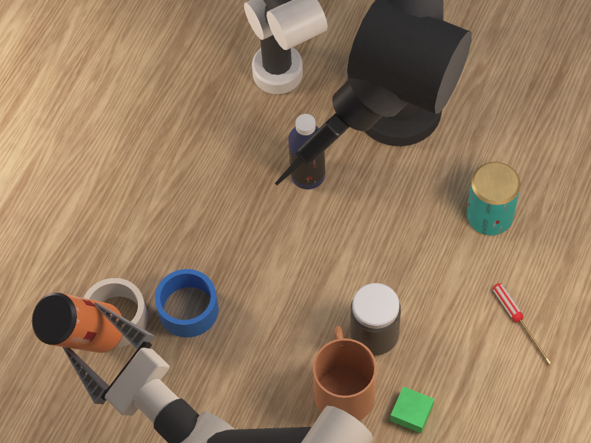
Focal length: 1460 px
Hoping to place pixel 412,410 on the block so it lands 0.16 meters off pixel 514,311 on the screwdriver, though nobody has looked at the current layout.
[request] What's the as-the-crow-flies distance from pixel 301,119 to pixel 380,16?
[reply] approximately 0.48 meters
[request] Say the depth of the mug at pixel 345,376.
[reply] approximately 2.17 meters
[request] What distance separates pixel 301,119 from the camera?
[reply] approximately 2.19 meters
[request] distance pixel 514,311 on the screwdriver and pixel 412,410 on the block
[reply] approximately 0.22 meters
